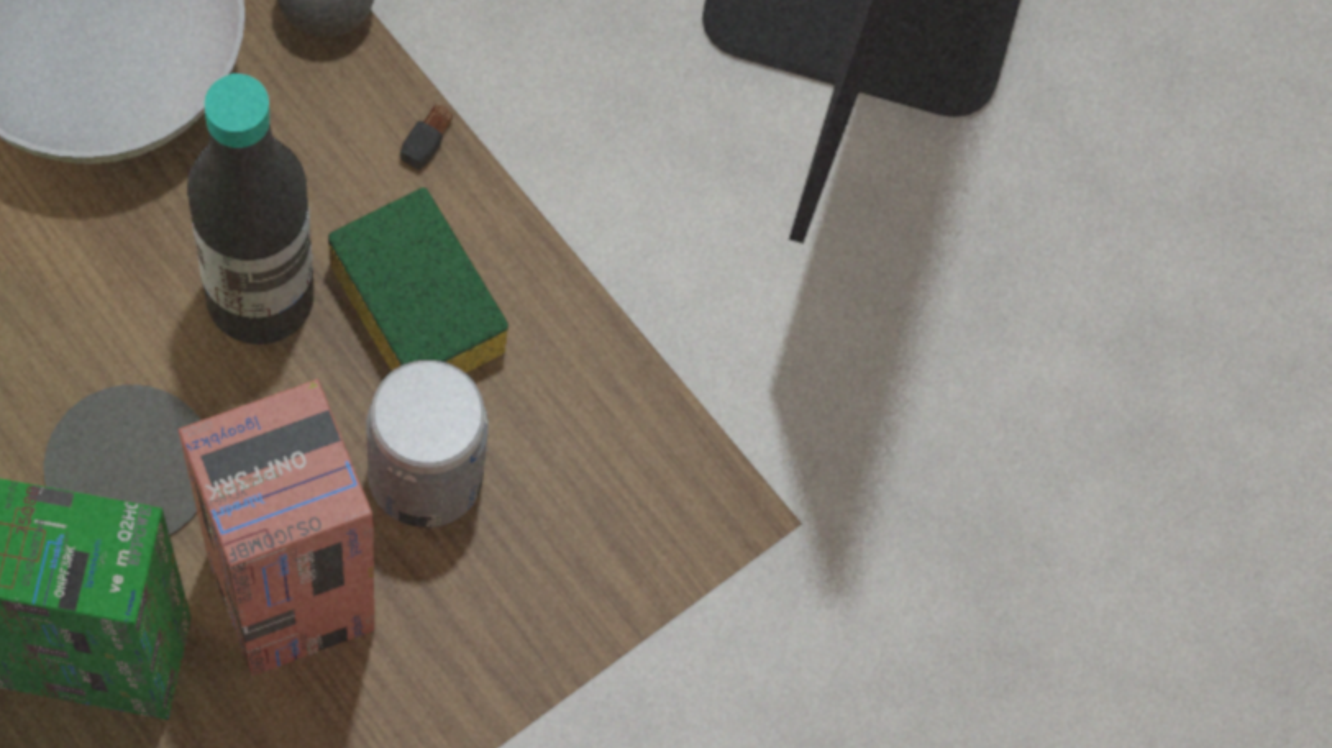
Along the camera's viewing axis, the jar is 1.3 meters out.
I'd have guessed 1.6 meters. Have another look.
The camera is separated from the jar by 1.3 meters.
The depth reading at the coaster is 1.4 meters.
